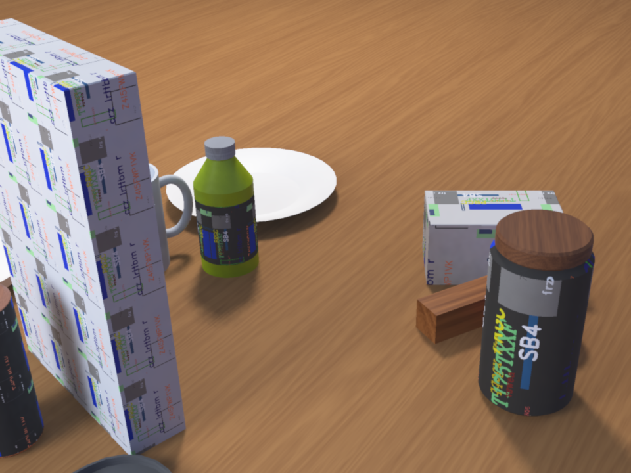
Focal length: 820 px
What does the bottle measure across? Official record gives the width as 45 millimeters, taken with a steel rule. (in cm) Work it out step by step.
Real size = 4.5 cm (from the question)
No estimate is needed, so the answer is 4.5 cm.
